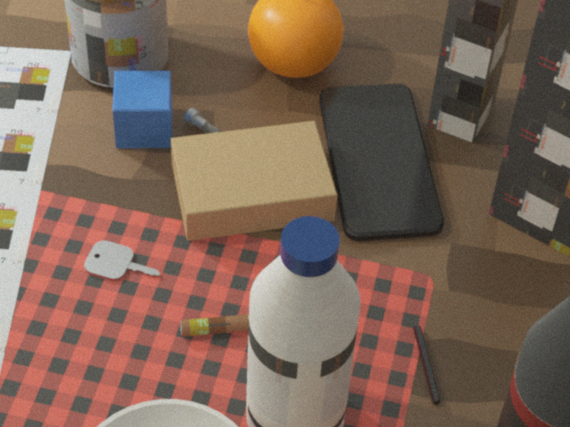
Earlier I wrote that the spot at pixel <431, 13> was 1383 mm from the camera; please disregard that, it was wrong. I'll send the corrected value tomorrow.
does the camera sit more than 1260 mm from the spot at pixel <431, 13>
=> No
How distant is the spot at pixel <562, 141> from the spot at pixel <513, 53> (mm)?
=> 210
